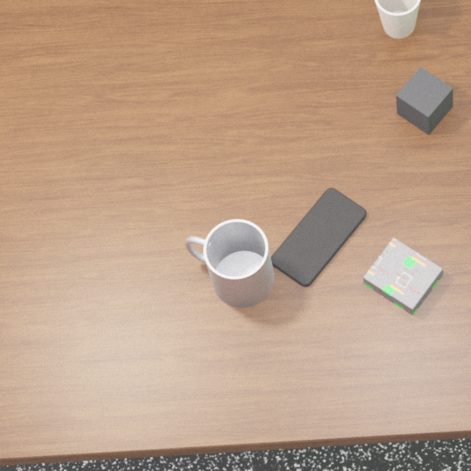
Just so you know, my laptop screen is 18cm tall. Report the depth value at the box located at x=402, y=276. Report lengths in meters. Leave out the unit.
2.65
